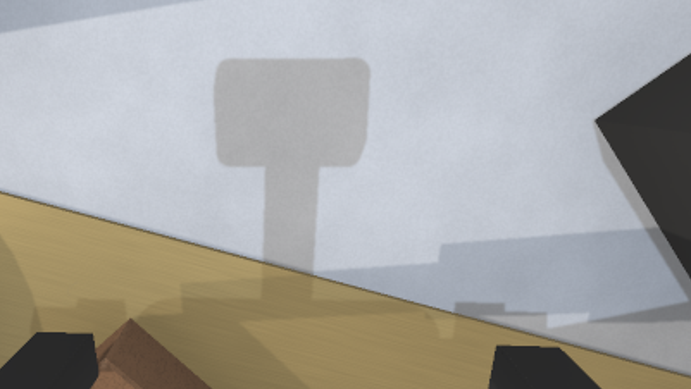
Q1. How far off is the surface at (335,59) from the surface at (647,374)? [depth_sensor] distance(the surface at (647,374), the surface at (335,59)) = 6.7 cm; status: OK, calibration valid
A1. 6.7 cm

